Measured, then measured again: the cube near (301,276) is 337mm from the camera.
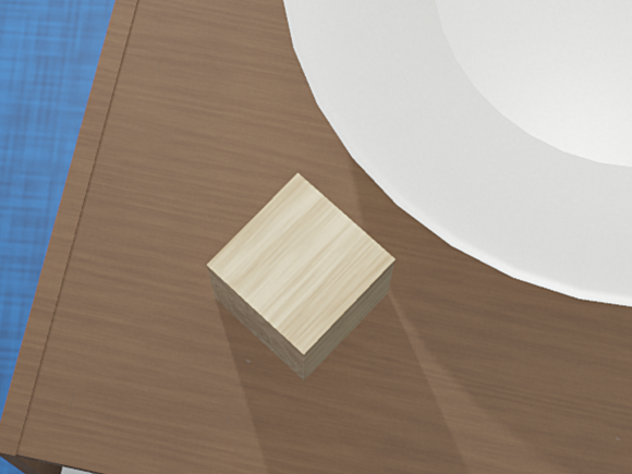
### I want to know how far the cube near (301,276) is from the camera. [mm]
337 mm

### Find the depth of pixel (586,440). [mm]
358 mm

